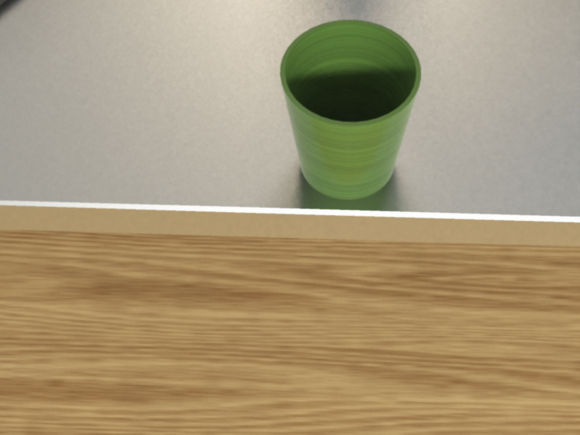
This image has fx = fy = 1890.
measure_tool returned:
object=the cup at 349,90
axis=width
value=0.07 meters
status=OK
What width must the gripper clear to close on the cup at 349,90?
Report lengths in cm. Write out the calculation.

True size ~ 7.0 cm (your figure)
No estimate is needed, so the answer is 7.0 cm.
